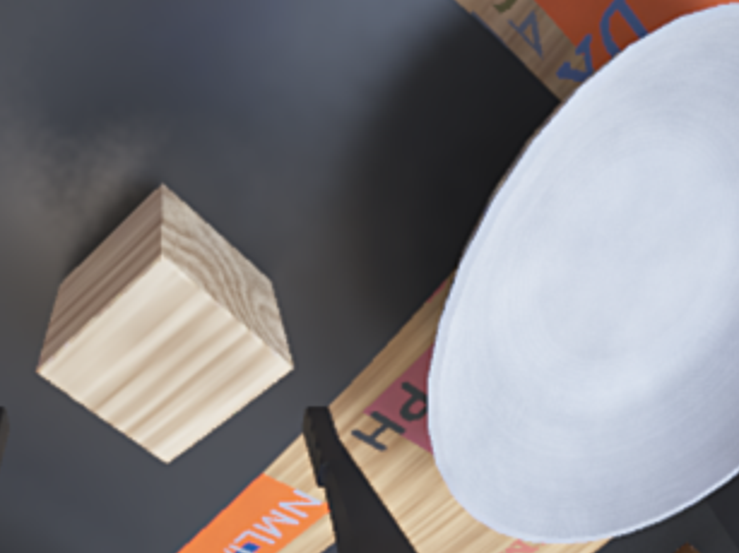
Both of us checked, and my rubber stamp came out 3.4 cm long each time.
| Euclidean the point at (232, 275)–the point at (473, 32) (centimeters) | 9 |
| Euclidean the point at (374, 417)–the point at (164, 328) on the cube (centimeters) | 11 |
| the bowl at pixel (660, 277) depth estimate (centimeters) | 23 |
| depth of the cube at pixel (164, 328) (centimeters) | 14 |
